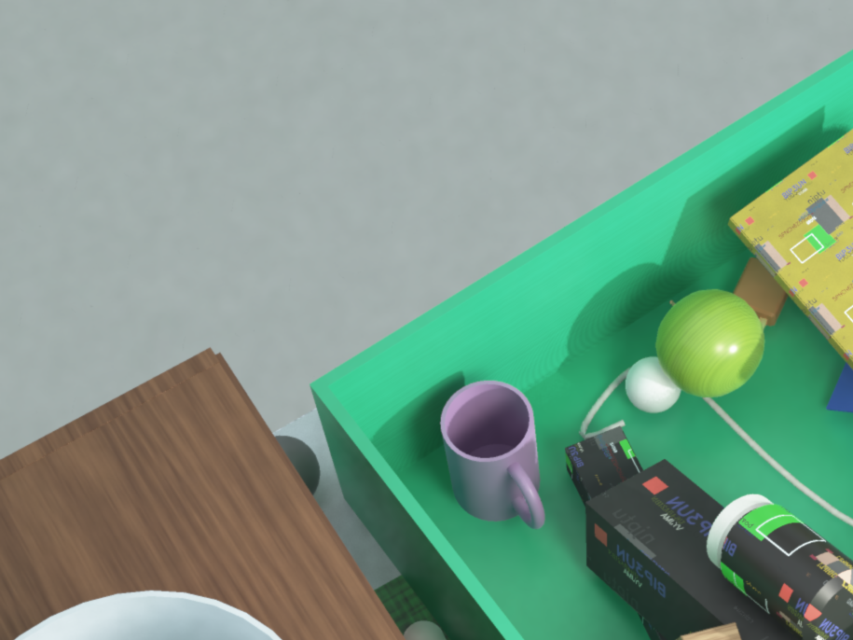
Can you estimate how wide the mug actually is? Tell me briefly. Just about 0.06 metres.
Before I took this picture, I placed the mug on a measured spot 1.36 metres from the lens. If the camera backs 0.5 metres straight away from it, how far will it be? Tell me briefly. Going by the figure you gave, it's 1.86 metres.
